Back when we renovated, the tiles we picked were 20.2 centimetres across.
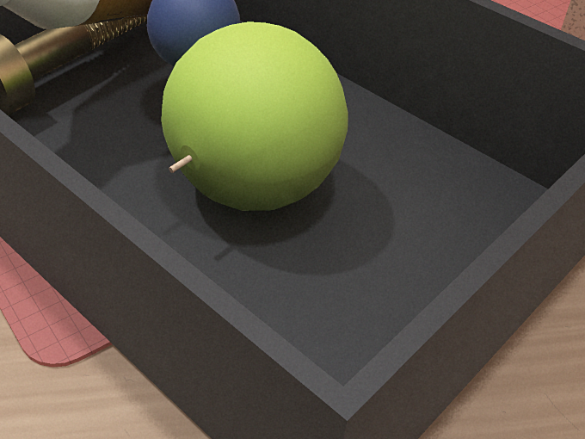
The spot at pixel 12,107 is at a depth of 36.8 centimetres.
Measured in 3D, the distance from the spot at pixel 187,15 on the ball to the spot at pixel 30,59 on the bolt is 9.3 centimetres.
